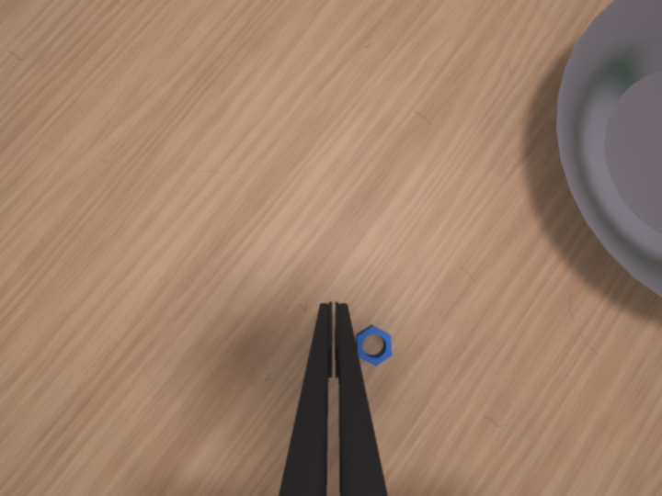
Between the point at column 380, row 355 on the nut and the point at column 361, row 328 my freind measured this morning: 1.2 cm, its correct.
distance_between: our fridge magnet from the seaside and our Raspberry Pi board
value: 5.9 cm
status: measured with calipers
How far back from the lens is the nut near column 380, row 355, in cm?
12.4 cm
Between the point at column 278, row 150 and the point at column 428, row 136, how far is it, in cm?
6.3 cm
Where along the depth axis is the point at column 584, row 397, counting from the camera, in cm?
12.7 cm
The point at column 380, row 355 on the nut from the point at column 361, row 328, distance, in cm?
1.2 cm
